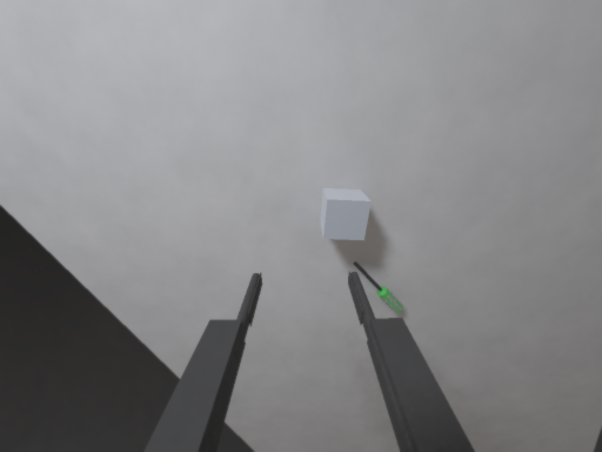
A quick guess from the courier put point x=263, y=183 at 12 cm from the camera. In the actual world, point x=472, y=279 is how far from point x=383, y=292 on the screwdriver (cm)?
approx. 12.7 cm
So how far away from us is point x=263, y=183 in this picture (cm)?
approx. 24.4 cm
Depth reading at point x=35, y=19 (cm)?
approx. 18.6 cm
